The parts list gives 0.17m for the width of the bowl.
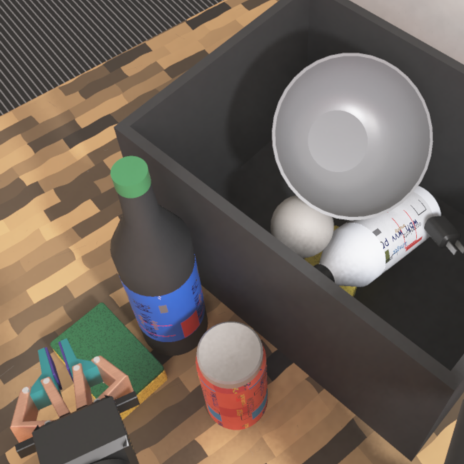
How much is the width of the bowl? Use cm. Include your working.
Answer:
Physical span ≈ 17.0 cm (from the question)
There's nothing to calculate: the width is 17.0 cm.
